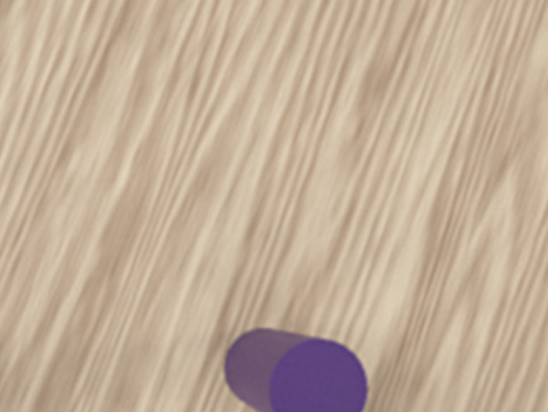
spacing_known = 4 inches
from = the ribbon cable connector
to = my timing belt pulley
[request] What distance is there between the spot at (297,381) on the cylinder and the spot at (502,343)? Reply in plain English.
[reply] ~5.3 inches
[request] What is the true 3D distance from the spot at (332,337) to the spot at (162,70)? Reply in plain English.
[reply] My estimate is 4.6 inches.
